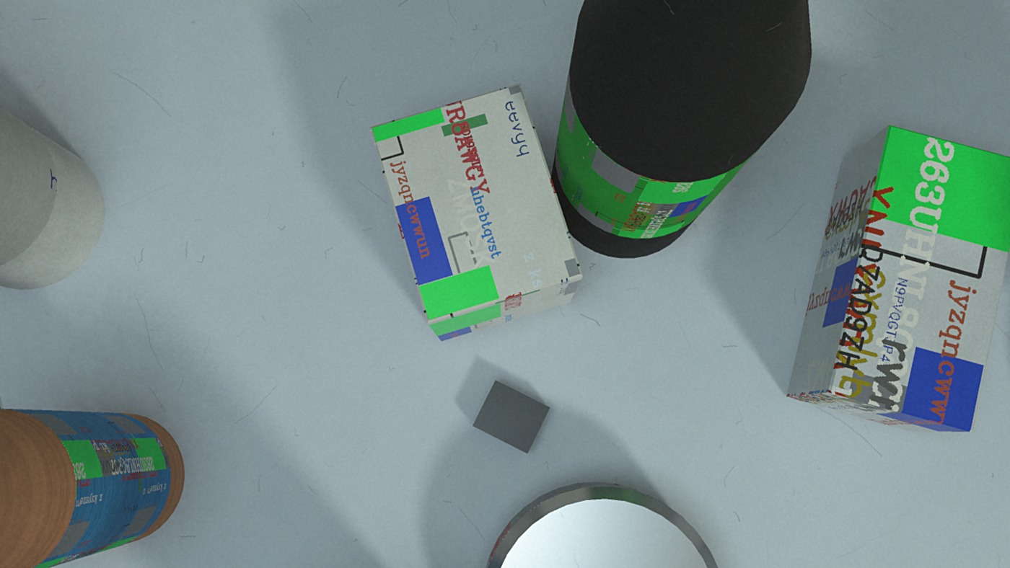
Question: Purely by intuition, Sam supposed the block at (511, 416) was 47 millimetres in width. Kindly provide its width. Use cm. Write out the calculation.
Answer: Distance from the camera ≈ 34.6 cm
Endpoints: (483, 403), (538, 430)
Size in pixels = √((538 - 483)² + (430 - 403)²) = 61 px
Focal length ≈ 920 px
Actual size = distance from the camera · size in pixels / focal length = 34.6 · 61 / 920 = 2.3 cm
